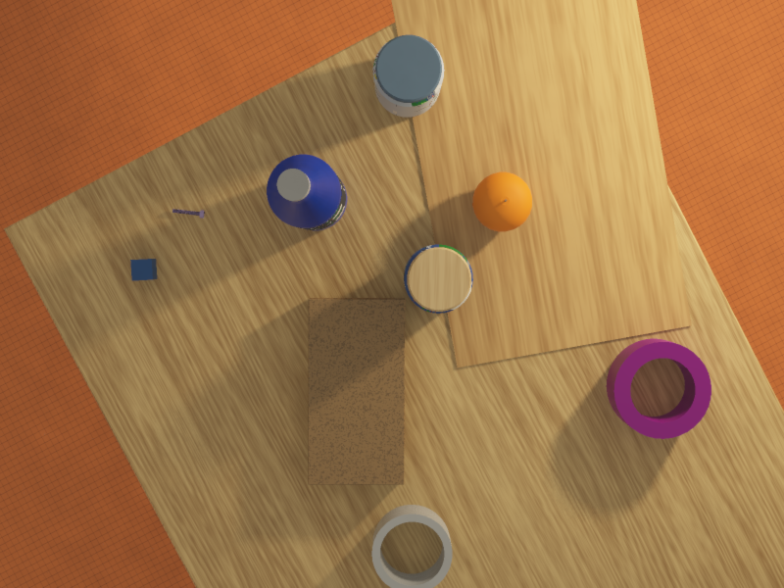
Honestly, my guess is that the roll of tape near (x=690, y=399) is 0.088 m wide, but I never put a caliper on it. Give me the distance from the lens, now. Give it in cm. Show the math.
Physical span: about 12.1 cm
Opposite edges: (611, 364), (706, 411)
Span in pixels = sqrt((706 - 611)^2 + (411 - 364)^2) = 106 px
Focal length: about 1120 px
Depth = focal length * physical span / span in pixels = 1120 * 12.1 / 106 = 127.8 cm
